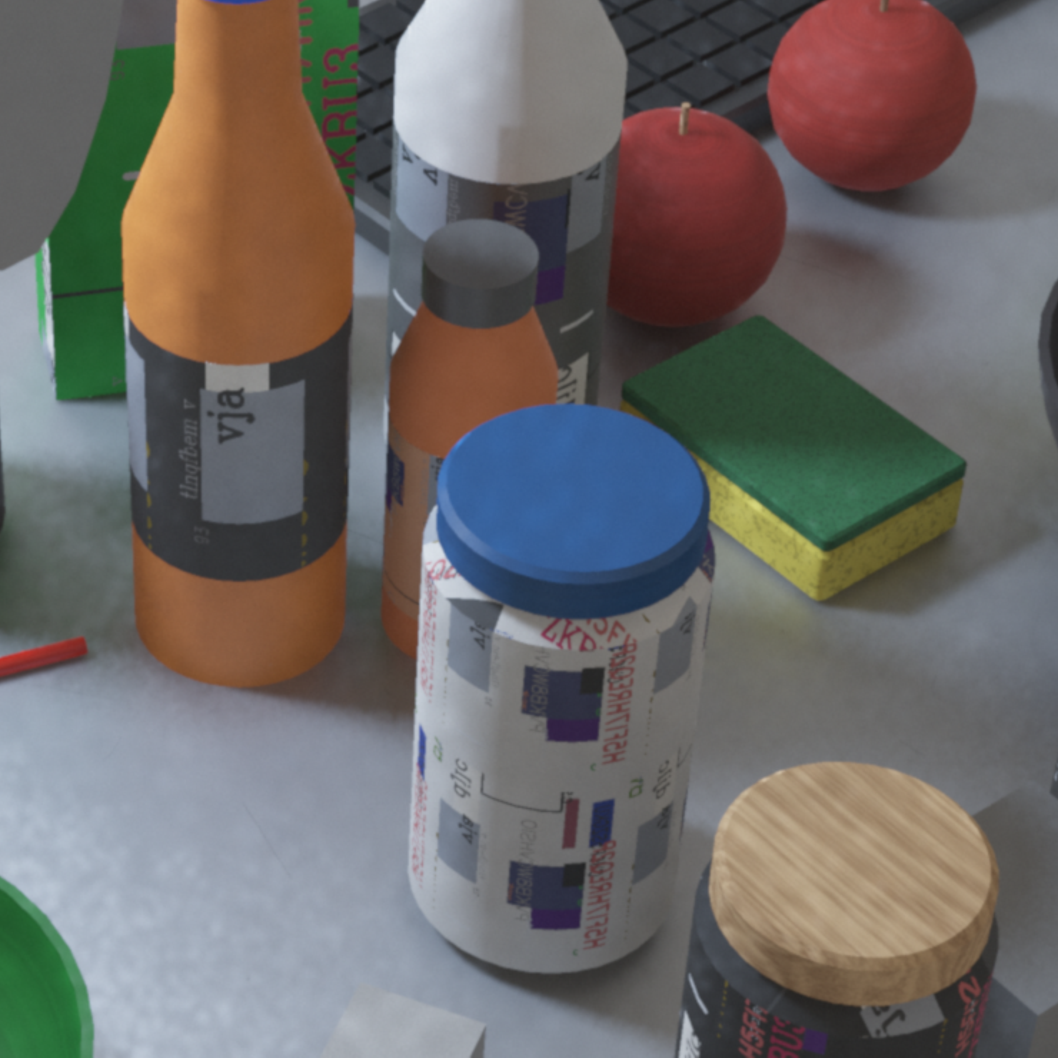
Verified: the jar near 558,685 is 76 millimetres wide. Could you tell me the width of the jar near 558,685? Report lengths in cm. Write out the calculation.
Physical size ≈ 7.6 cm (your figure)
No estimate is needed, so the answer is 7.6 cm.
